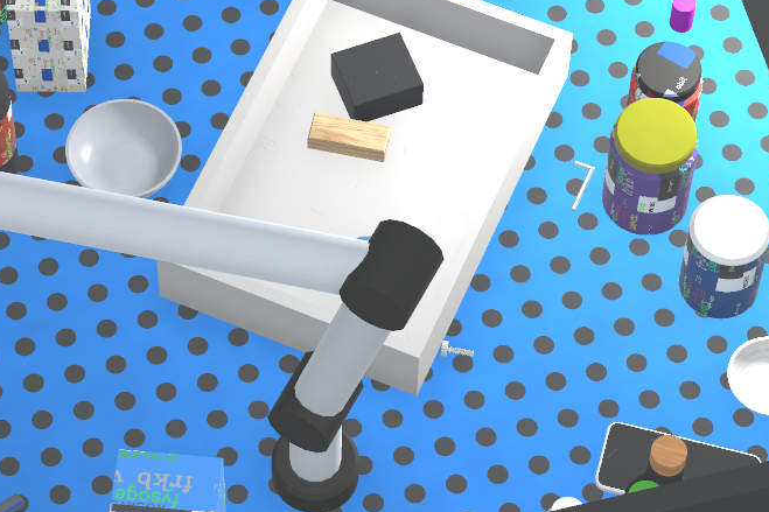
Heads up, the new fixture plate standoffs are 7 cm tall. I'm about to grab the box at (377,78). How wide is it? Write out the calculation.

Depth ~ 324.8 cm
Endpoints: (338, 91), (415, 66)
Size in pixels = sqrt((415 - 338)**2 + (91 - 66)**2) = 81 px
Focal length ~ 3400 px
True size = depth * size in pixels / focal length = 324.8 * 81 / 3400 = 7.7 cm
